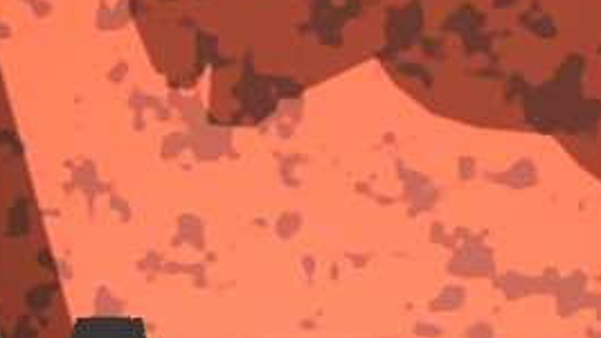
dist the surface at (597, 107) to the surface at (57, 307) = 95 millimetres.
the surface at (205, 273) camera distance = 158 millimetres.
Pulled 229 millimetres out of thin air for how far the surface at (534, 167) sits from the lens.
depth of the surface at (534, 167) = 148 millimetres.
